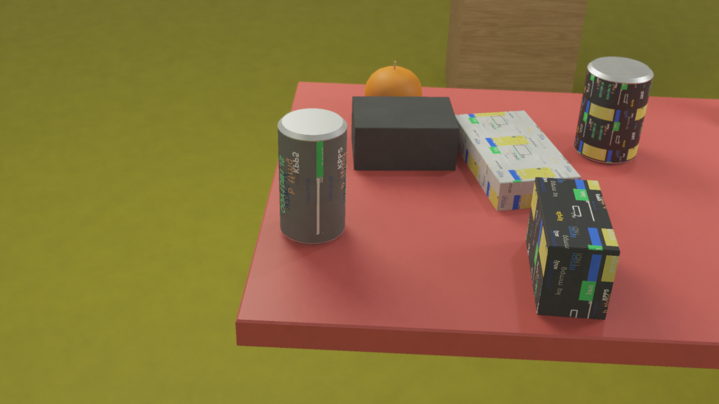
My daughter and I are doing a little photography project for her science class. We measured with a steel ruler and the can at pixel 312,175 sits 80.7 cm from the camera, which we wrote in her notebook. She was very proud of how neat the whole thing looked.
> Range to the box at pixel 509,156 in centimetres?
That's 95 cm.
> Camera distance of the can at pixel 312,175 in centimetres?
The stated value is 80.7 cm.
